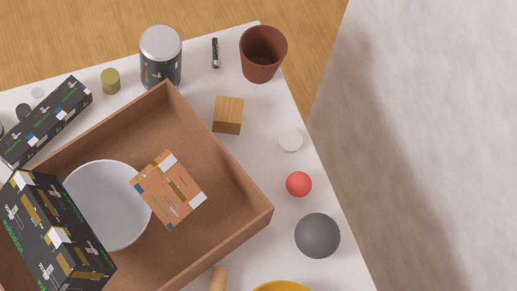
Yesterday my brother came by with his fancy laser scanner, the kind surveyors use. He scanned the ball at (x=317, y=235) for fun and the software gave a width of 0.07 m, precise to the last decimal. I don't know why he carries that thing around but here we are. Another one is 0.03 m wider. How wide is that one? 0.1 m
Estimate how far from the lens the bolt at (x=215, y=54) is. 1.51 m
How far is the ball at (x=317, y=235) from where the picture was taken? 1.3 m
